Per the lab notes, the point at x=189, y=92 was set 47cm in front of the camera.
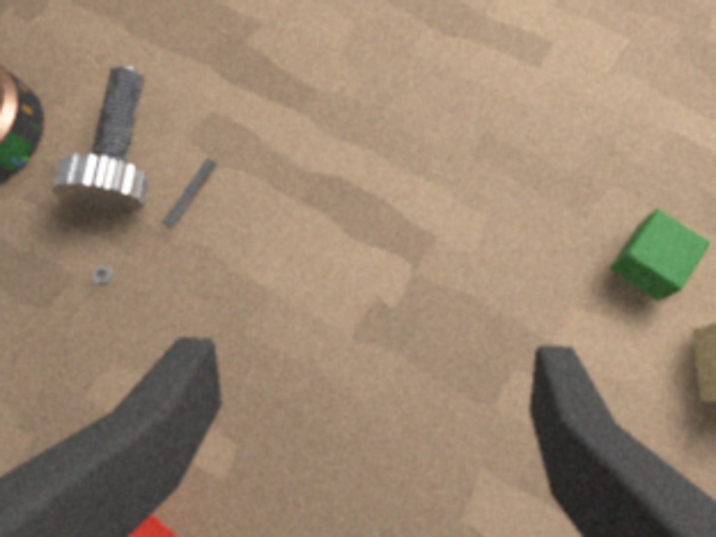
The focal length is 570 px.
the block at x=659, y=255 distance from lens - 35cm.
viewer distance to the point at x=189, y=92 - 47cm.
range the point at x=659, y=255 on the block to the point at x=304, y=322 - 25cm.
